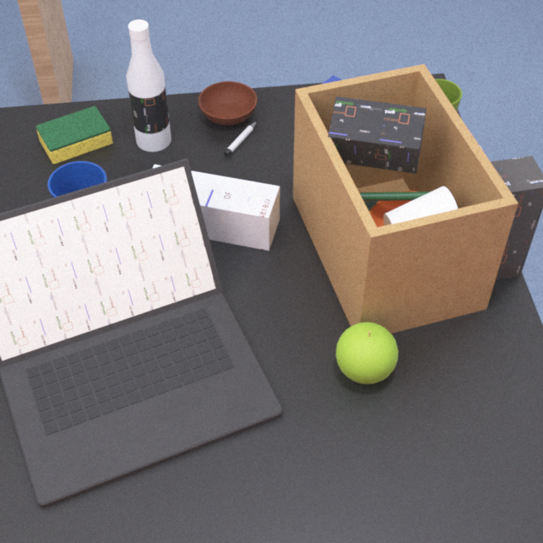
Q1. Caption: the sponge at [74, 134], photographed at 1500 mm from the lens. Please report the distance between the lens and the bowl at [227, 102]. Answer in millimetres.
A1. 1599 mm

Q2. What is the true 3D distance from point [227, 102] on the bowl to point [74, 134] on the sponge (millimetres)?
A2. 281 mm

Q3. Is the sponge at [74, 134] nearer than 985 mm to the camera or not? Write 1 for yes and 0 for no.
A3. 0

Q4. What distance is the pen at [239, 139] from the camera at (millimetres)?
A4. 1527 mm

